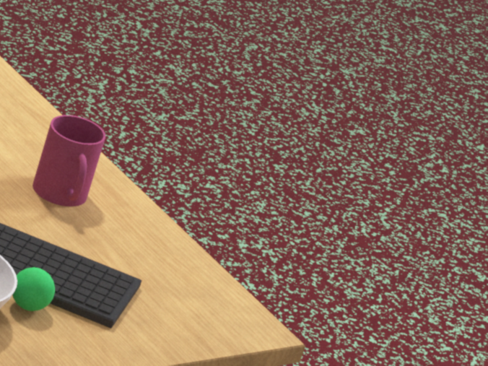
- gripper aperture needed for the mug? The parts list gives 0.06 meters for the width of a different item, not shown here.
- 0.08 meters
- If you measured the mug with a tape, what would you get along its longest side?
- 0.13 meters
